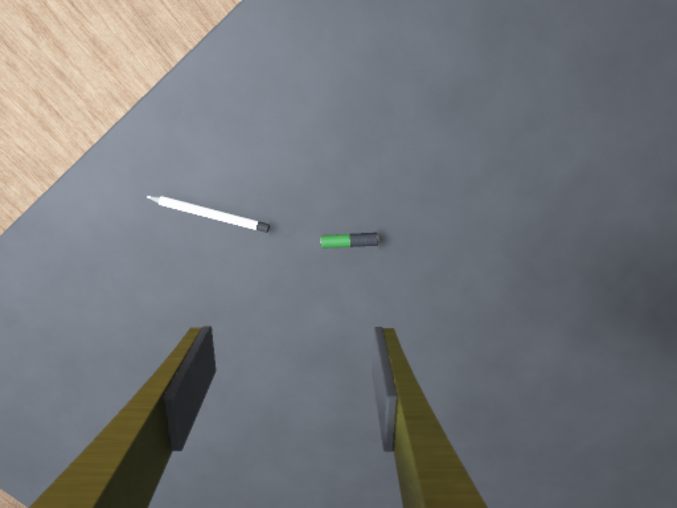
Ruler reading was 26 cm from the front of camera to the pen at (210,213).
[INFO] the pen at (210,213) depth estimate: 26 cm
